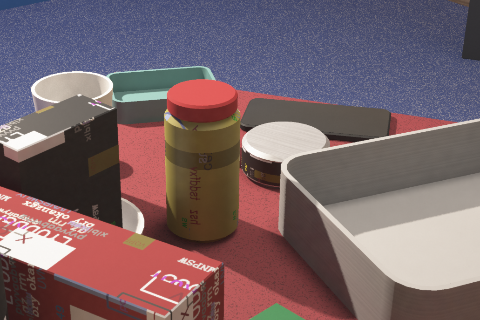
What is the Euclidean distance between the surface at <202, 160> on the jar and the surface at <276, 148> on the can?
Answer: 14.5 centimetres
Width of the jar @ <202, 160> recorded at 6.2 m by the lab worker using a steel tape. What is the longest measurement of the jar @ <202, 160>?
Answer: 13.8 centimetres
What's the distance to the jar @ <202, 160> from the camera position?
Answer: 75.4 centimetres
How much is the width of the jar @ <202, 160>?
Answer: I think there's been a mix-up: it looks like 6.2 centimetres, not 6.2 m.
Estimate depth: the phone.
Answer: 100 centimetres
